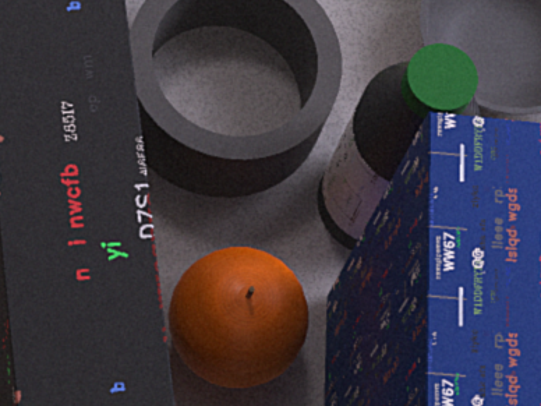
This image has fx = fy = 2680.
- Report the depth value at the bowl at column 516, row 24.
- approximately 128.7 centimeters
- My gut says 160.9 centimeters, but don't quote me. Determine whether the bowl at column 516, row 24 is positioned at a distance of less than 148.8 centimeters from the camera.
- yes
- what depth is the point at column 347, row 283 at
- approximately 117.2 centimeters
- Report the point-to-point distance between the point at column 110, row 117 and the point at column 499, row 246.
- approximately 15.7 centimeters
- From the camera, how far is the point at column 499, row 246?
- approximately 100.8 centimeters
